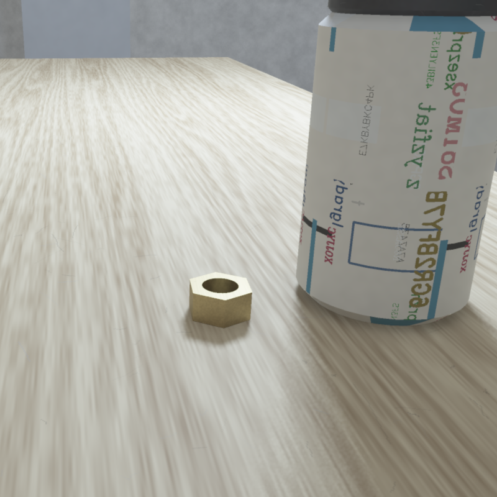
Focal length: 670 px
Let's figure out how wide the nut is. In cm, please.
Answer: 2.7
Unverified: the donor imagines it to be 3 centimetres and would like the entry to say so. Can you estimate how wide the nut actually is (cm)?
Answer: 2.7
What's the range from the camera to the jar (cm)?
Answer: 25.7
